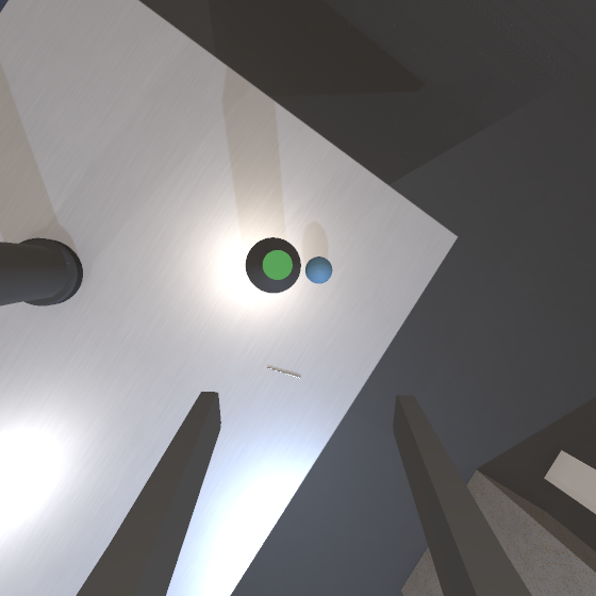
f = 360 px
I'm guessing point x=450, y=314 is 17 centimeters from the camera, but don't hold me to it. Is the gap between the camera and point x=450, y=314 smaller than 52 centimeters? Nope
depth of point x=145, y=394 53 centimeters
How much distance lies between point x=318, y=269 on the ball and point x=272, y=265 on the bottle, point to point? 16 centimeters
